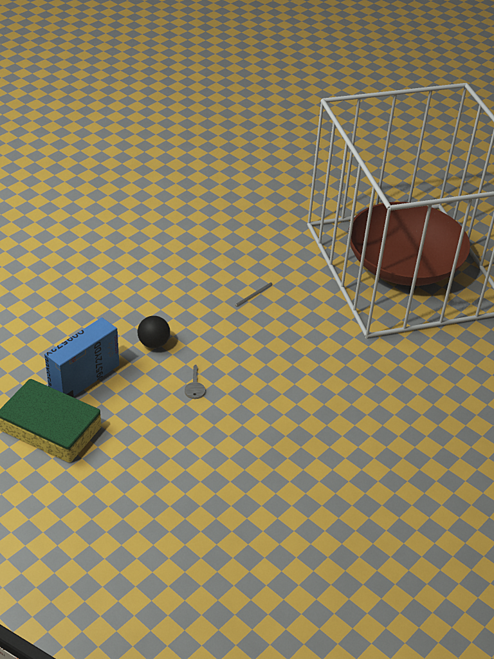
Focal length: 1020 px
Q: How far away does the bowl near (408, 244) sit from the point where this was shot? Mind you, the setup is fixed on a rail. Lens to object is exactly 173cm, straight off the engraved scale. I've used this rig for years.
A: 173cm.
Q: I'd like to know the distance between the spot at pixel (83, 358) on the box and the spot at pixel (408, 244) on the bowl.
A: 61.7cm.
